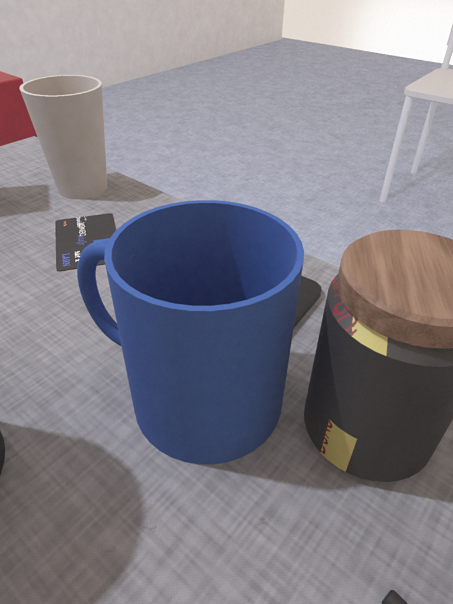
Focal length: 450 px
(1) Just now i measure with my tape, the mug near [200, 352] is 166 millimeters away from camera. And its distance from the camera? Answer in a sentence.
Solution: The range from the camera to the mug near [200, 352] is 166 millimeters.
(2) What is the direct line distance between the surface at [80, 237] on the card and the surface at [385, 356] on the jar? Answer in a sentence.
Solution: The Euclidean distance from the surface at [80, 237] on the card to the surface at [385, 356] on the jar measures 286 millimeters.
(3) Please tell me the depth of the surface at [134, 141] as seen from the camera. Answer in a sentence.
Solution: In camera coordinates, the surface at [134, 141] has a depth of 2244 millimeters.
